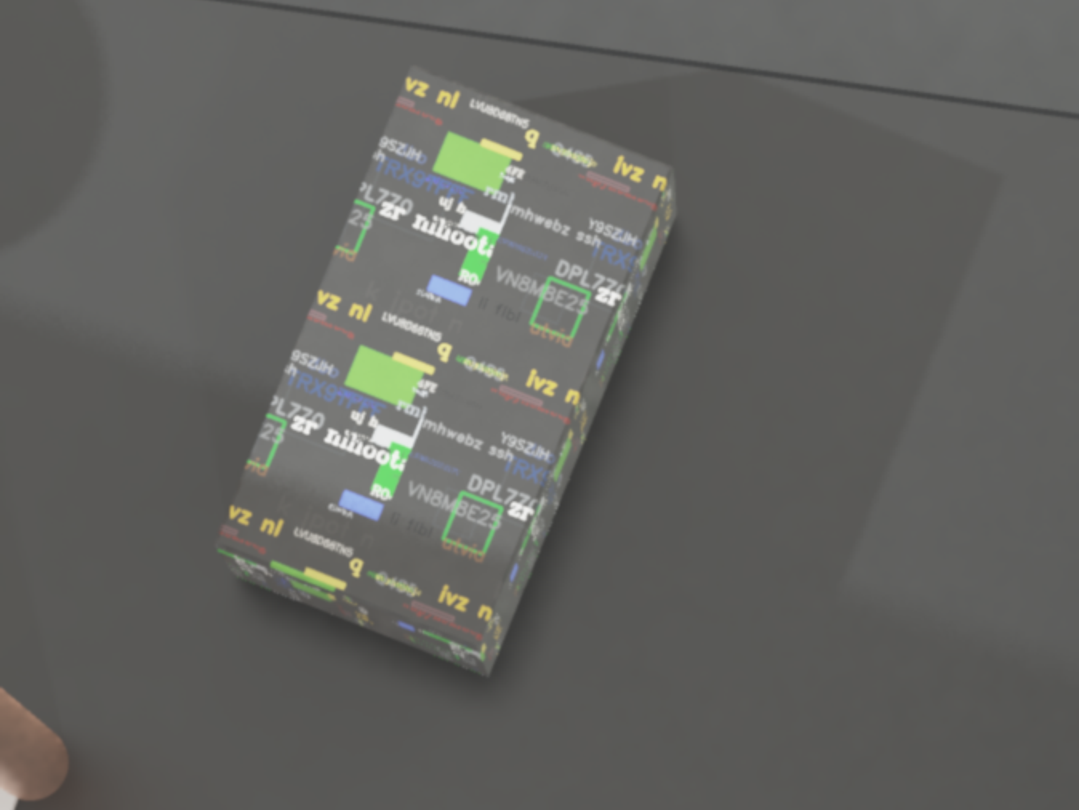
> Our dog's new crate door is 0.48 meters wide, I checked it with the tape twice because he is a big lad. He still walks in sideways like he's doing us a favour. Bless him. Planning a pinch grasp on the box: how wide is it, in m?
0.08
